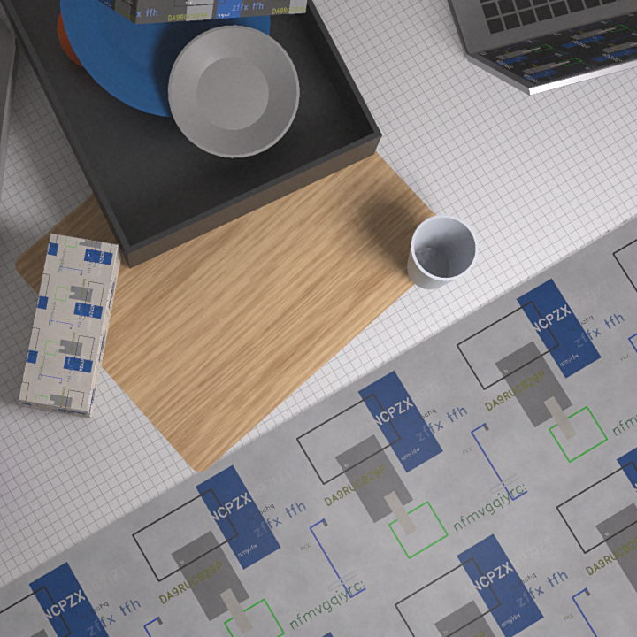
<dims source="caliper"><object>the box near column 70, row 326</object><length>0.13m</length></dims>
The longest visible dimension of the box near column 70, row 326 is 0.13m.
